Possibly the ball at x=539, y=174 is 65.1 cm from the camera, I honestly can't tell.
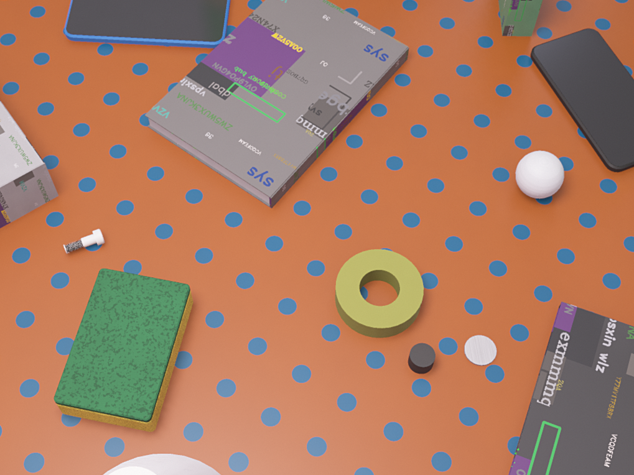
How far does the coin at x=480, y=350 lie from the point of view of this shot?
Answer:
roughly 74.6 cm
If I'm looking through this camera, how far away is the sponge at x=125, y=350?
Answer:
roughly 71.5 cm
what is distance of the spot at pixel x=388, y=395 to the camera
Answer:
roughly 73 cm
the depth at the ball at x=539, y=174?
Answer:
roughly 78.7 cm
